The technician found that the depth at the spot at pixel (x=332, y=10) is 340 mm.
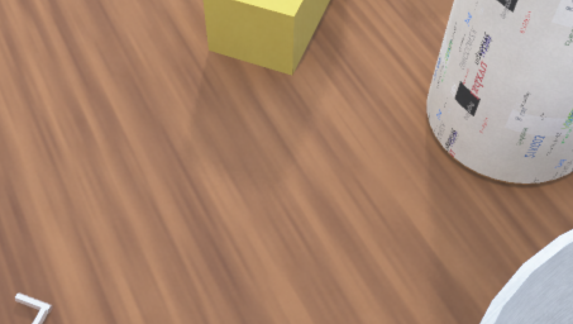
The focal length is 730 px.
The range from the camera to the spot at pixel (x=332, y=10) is 340 mm.
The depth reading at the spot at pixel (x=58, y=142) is 298 mm.
